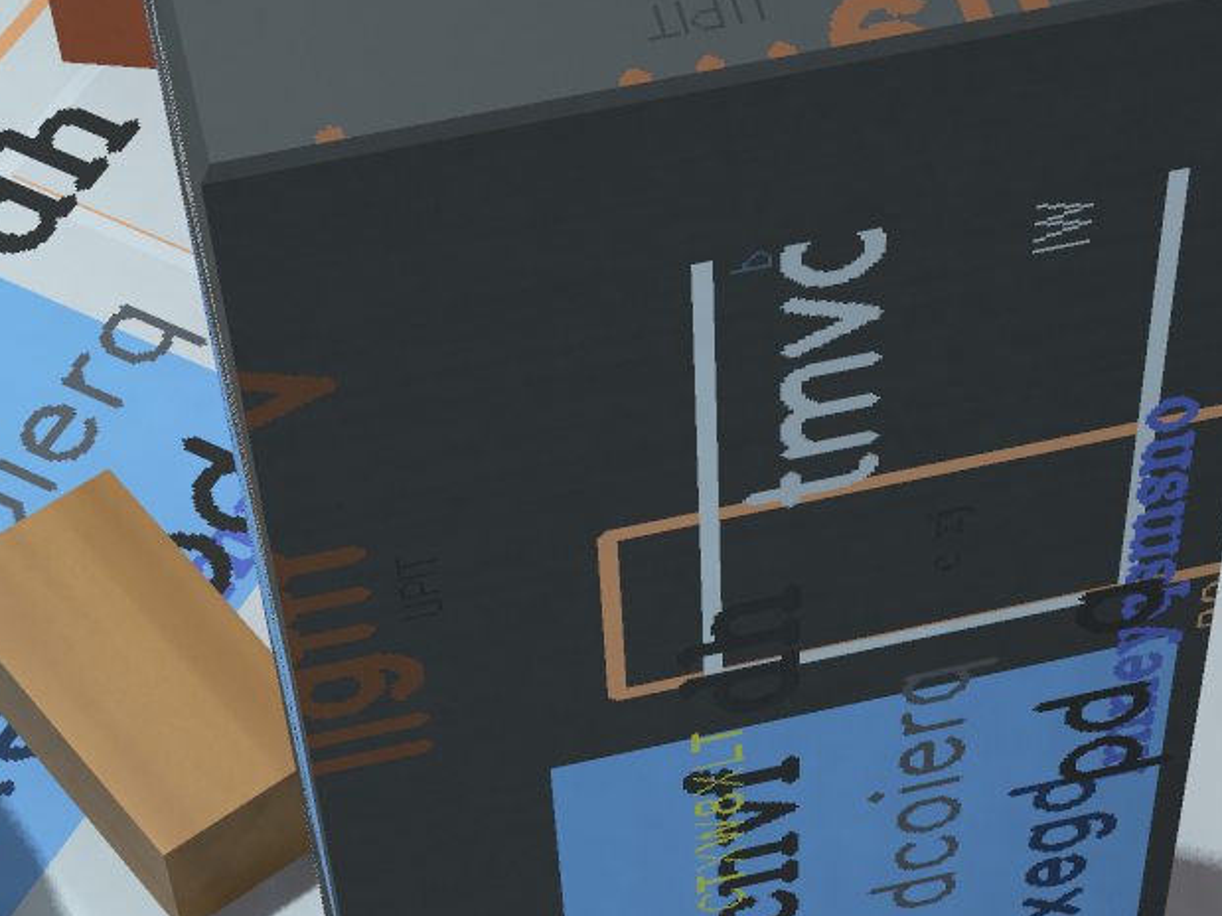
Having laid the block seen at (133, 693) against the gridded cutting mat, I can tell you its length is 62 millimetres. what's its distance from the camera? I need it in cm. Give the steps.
Physical span ≈ 6.2 cm, as given
Edges: (8, 530), (287, 865)
Apparent span = √((287 − 8)² + (865 − 530)²) = 436 px
Focal length ≈ 3870 px
Distance from the camera = focal length × physical span / apparent span = 3870 × 6.2 / 436 = 55.0 cm
